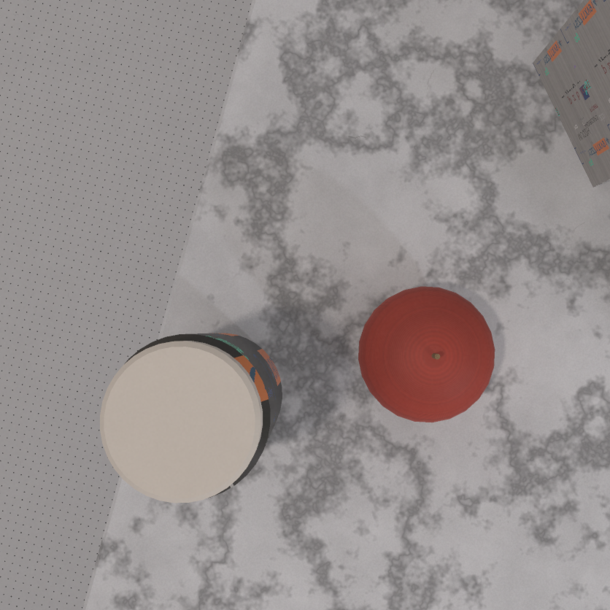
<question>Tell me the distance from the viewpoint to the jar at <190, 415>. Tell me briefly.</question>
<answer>The z-distance from the camera to the jar at <190, 415> is 32.1 cm.</answer>
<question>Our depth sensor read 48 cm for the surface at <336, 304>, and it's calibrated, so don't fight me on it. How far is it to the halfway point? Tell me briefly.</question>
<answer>It works out to 24 cm.</answer>
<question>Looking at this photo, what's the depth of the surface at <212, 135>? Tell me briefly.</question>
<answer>Along the camera's viewing axis, the surface at <212, 135> is 119.4 cm out.</answer>
